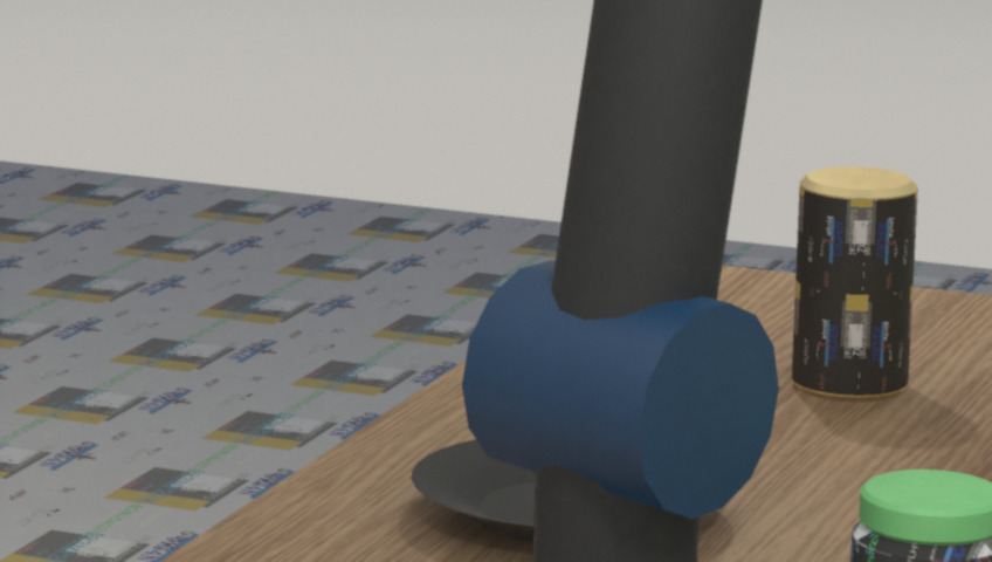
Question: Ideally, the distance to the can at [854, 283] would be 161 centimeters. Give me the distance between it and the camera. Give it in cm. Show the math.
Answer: True size: about 13.3 cm
Edges: (848, 401), (859, 166)
Apparent size = sqrt((859 - 848)^2 + (401 - 166)^2) = 235 px
Focal length: about 3680 px
Distance = focal length * true size / apparent size = 3680 * 13.3 / 235 = 208.3 cm
